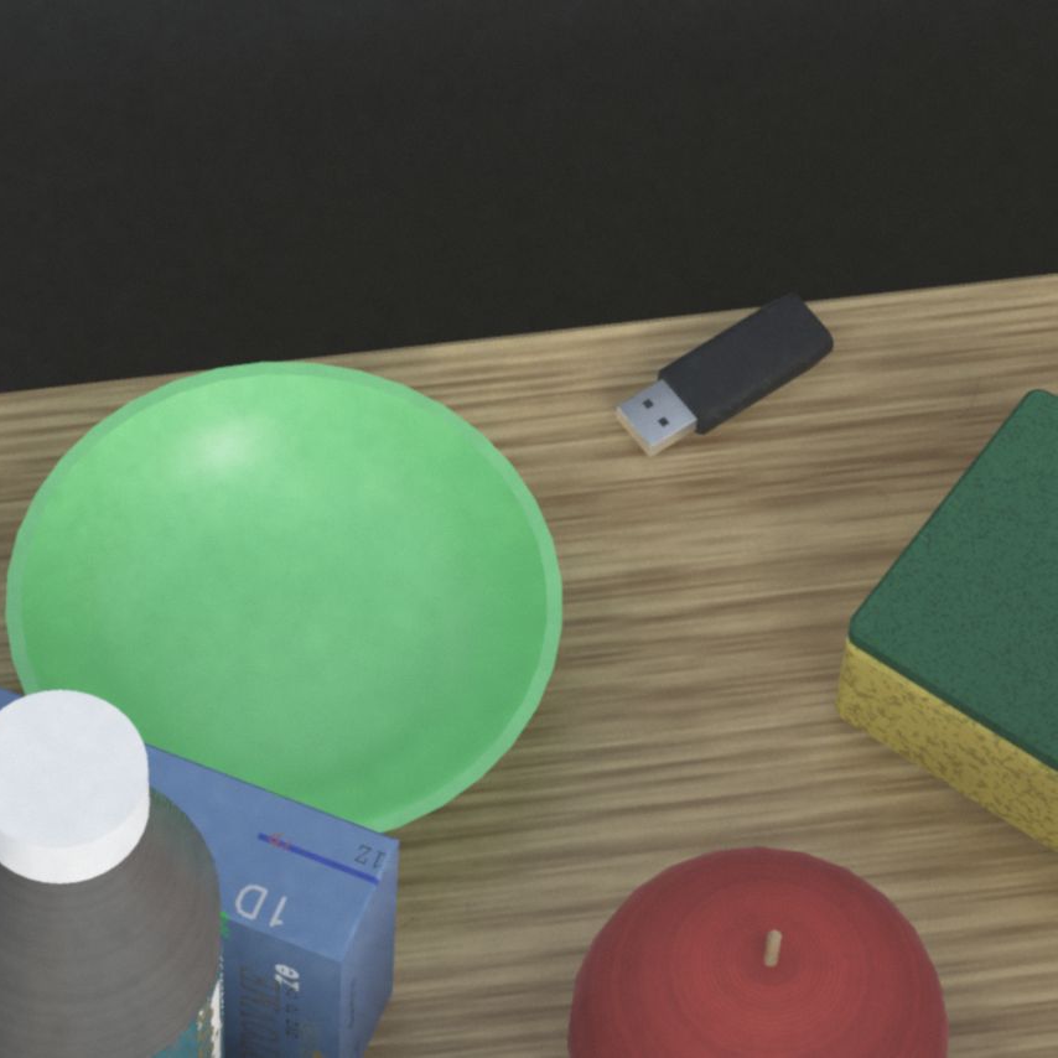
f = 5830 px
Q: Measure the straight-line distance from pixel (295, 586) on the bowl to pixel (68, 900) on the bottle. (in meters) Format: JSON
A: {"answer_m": 0.202}
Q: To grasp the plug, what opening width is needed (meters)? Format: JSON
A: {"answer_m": 0.016}
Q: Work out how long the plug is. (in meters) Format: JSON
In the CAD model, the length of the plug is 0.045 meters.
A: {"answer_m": 0.045}
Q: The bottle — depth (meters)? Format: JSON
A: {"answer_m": 0.942}
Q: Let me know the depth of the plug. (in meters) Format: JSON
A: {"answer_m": 1.143}
